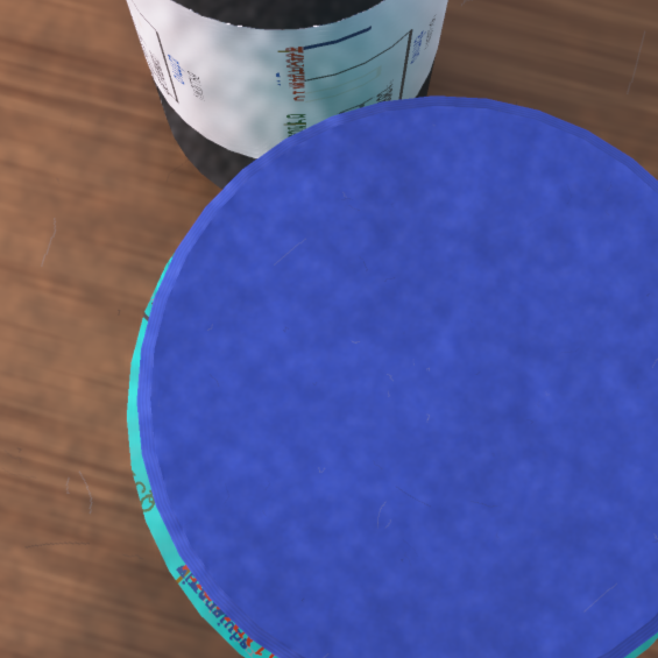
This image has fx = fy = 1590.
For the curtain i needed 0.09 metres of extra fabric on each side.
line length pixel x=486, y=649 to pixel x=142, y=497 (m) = 0.05
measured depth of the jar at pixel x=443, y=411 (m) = 0.21
